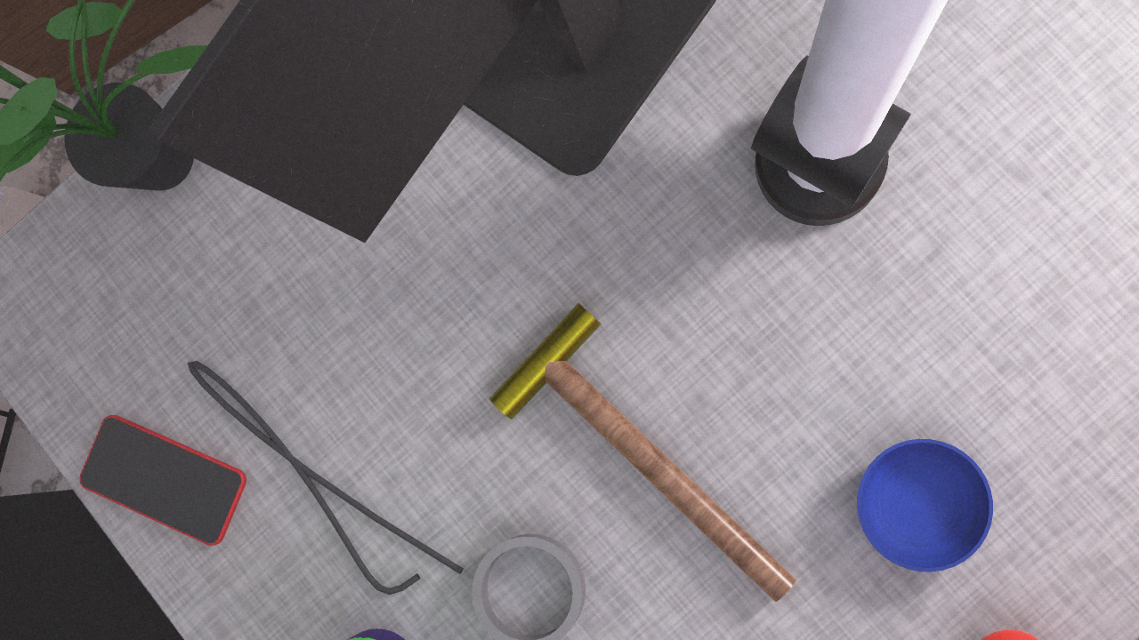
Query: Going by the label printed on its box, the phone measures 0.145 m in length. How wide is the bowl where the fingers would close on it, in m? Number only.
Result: 0.102
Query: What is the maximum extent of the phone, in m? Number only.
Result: 0.145
